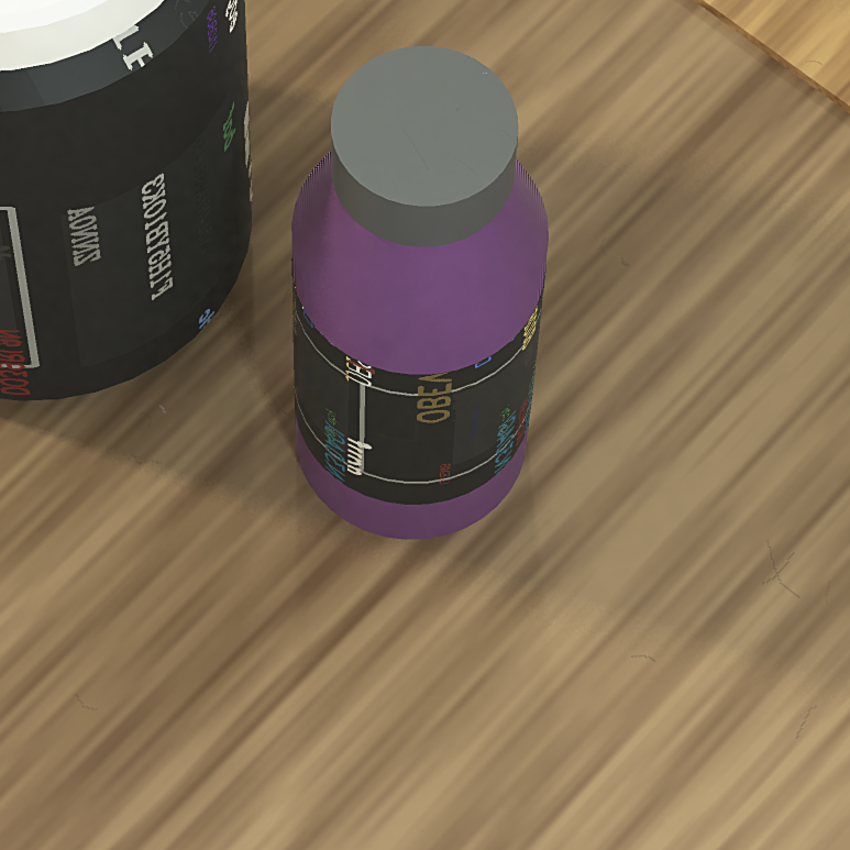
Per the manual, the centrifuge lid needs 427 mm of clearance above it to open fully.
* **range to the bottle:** 591 mm
